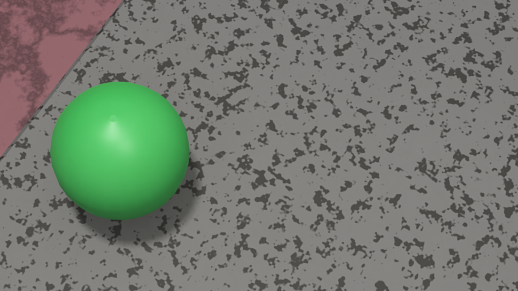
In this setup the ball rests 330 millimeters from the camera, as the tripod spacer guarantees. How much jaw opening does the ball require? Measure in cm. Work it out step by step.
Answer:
Distance from the camera = 33.0 cm, as given
Endpoints: (50, 150), (188, 150)
Size in pixels = 188 - 50 = 138 px
Focal length ≈ 930 px
Real size = distance from the camera × size in pixels / focal length = 33.0 × 138 / 930 = 4.9 cm
